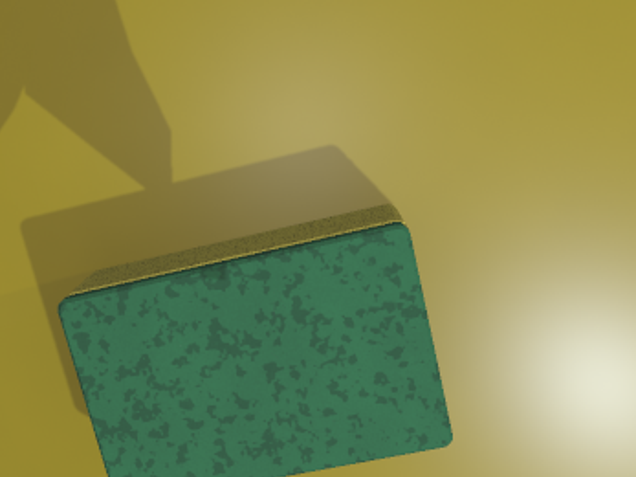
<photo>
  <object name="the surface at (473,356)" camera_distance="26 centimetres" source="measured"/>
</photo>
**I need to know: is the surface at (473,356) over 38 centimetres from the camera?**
nope

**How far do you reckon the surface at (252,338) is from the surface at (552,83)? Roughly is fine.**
Straight line: 11 centimetres.

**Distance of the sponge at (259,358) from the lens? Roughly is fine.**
22 centimetres.

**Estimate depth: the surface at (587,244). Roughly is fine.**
That's 25 centimetres.

